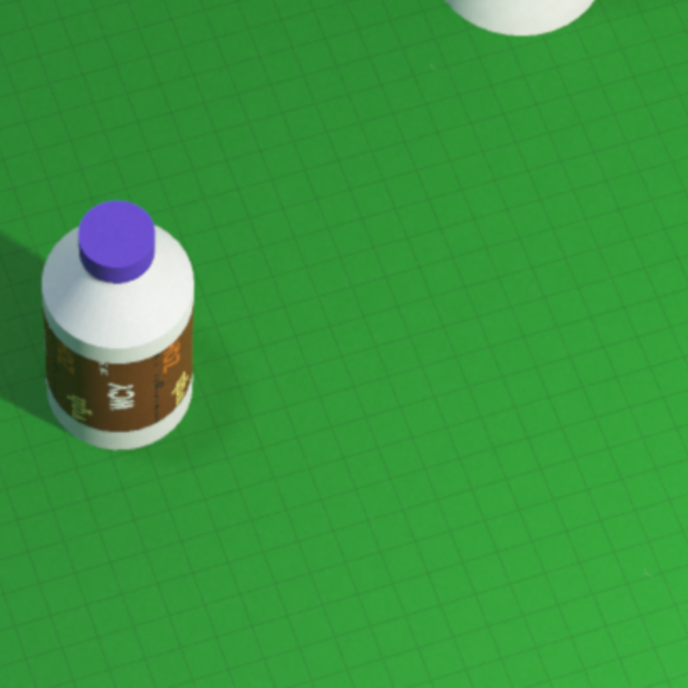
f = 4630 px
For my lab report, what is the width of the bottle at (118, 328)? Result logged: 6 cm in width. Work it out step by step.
Actual size = 6.0 cm (given)
No estimate is needed, so the answer is 6.0 cm.
